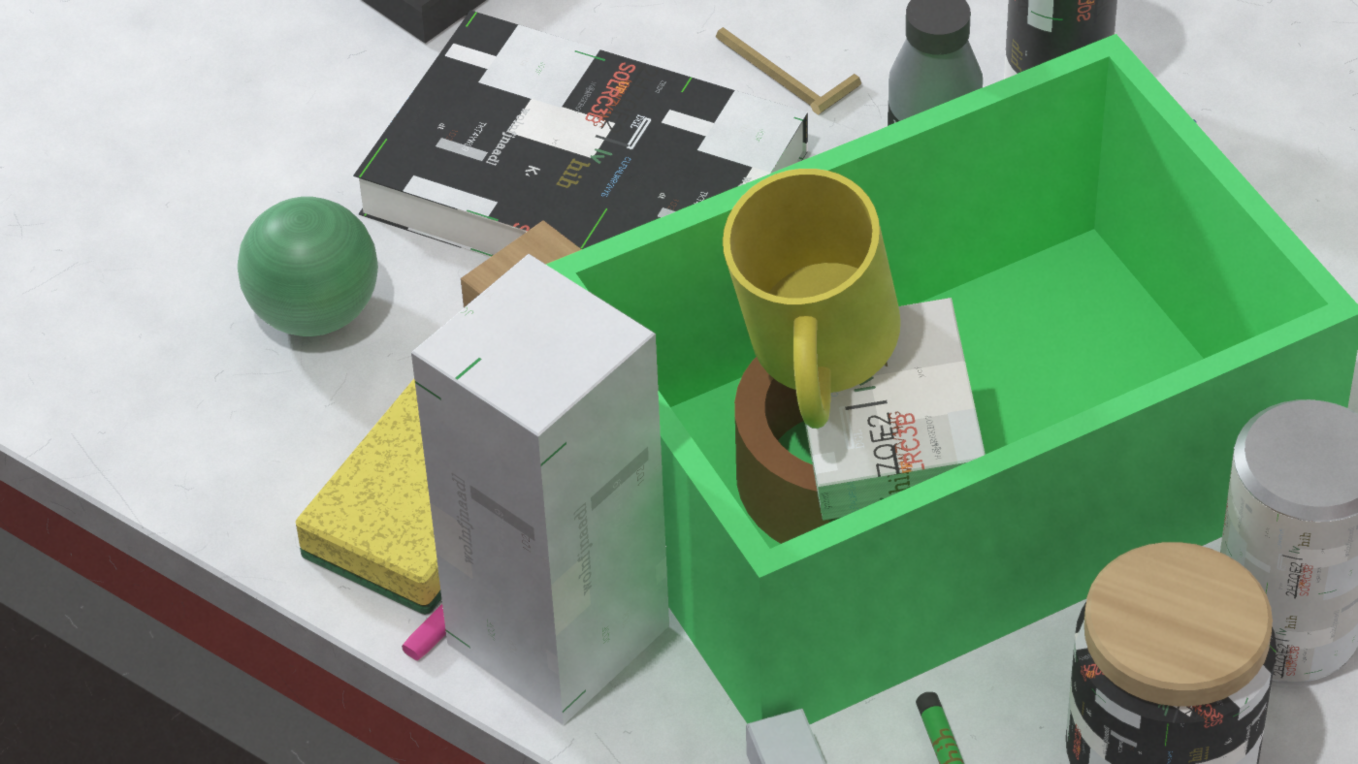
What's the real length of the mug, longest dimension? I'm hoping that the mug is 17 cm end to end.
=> around 10 cm
